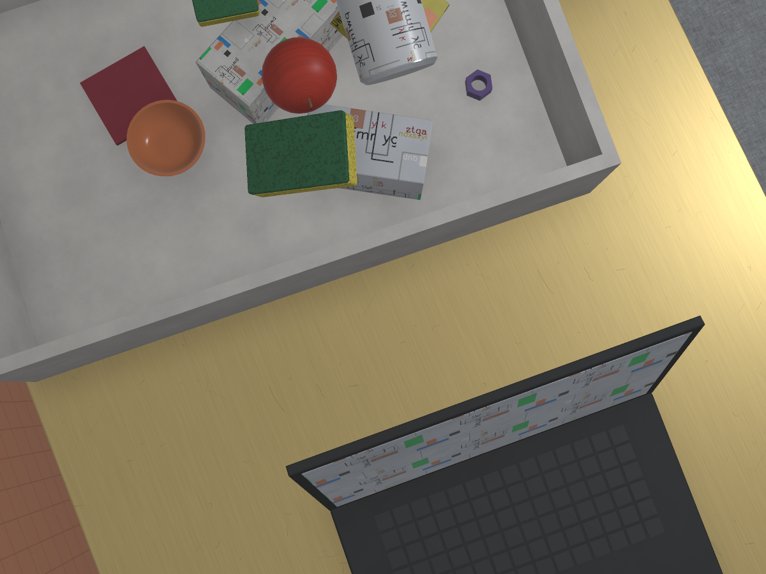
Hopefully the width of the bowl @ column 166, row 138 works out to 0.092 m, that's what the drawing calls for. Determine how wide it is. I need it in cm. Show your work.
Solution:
Distance ≈ 87.8 cm
Edges: (126, 138), (205, 138)
Span in pixels = 205 - 126 = 79 px
Focal length ≈ 860 px
Actual span = distance * span in pixels / focal length = 87.8 * 79 / 860 = 8.1 cm
